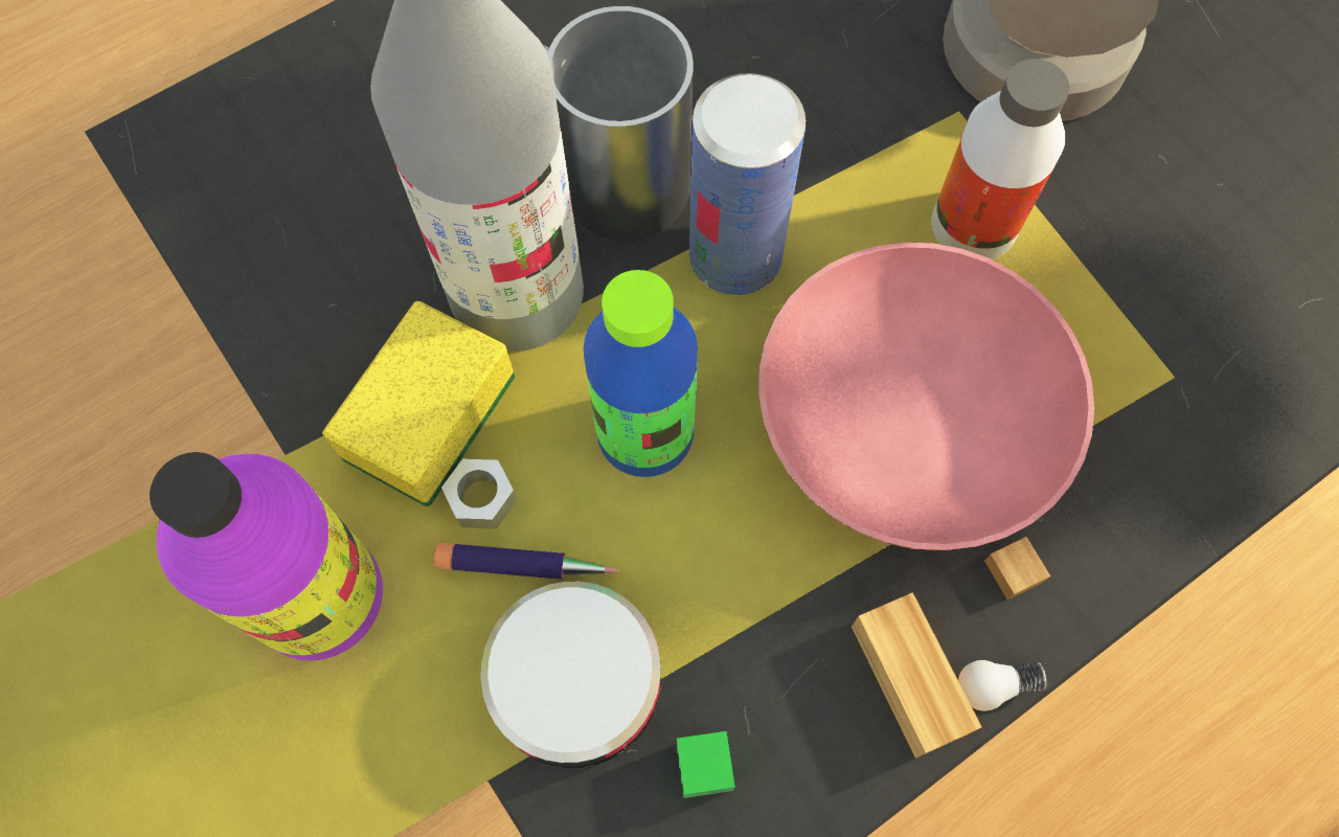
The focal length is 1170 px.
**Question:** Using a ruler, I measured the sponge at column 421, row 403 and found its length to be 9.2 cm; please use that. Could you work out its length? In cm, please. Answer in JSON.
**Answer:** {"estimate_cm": 9.2}

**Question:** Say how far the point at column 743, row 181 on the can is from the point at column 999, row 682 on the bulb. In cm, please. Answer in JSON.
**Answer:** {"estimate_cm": 26.7}

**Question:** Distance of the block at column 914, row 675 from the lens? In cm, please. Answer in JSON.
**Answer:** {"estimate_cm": 55.7}

